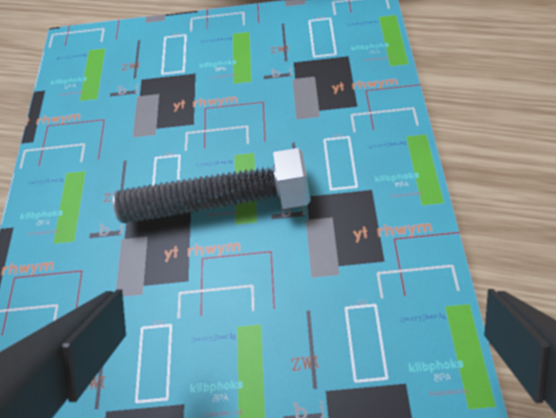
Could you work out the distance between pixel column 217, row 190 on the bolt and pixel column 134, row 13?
5.2 inches
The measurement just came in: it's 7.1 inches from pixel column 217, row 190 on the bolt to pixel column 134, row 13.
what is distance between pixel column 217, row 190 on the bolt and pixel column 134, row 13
7.1 inches
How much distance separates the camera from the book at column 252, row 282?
8.3 inches
